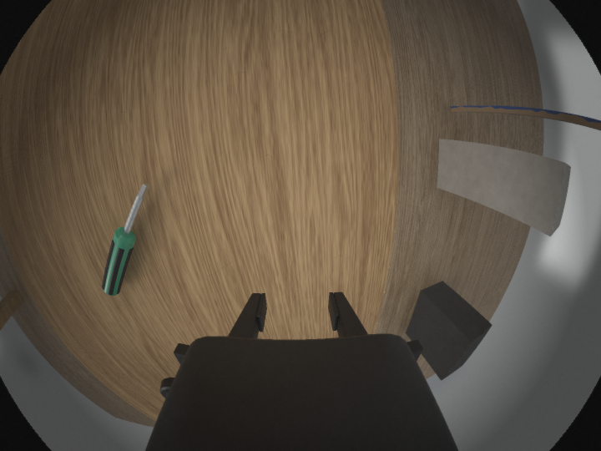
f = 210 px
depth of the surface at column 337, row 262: 19cm
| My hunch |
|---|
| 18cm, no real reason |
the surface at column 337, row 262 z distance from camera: 19cm
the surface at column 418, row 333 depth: 161cm
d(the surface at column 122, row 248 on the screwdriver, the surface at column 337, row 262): 19cm
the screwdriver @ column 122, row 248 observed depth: 12cm
